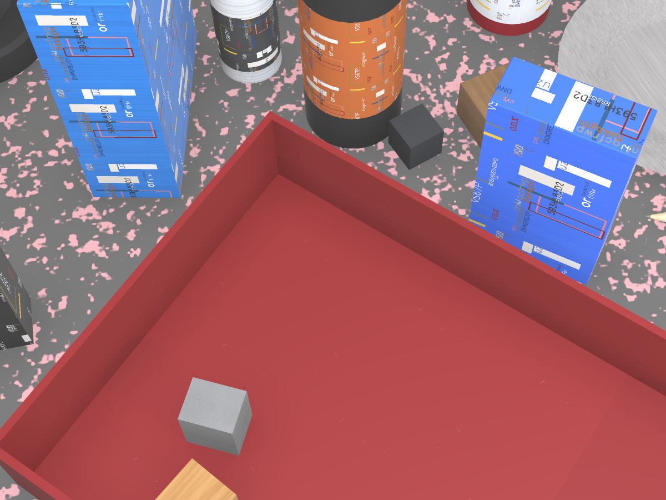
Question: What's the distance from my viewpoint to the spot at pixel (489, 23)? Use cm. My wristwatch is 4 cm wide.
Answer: 92.1 centimeters

